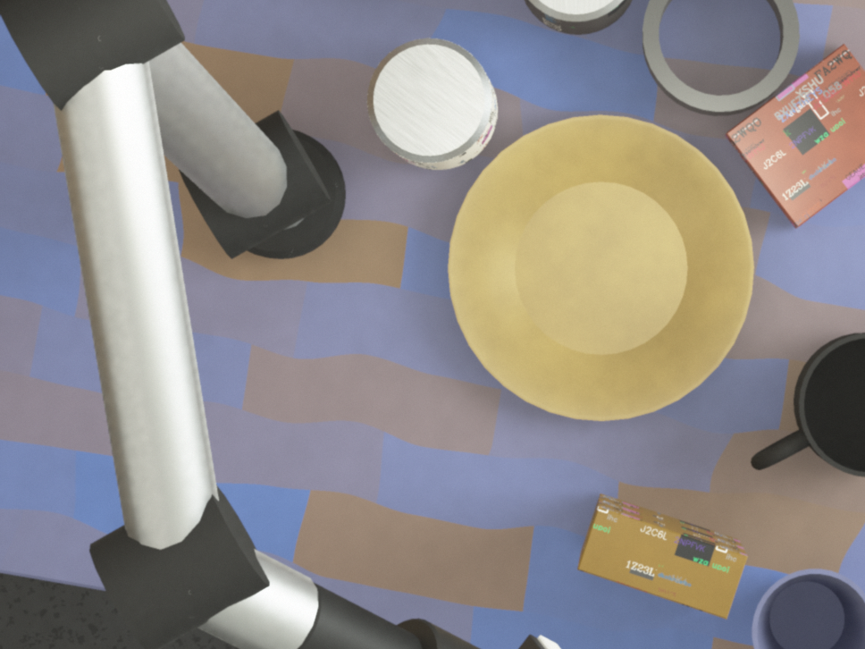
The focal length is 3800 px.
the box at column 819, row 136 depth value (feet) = 7.6
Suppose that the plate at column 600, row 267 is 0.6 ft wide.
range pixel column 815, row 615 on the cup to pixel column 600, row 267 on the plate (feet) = 0.8
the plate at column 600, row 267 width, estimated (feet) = 0.6
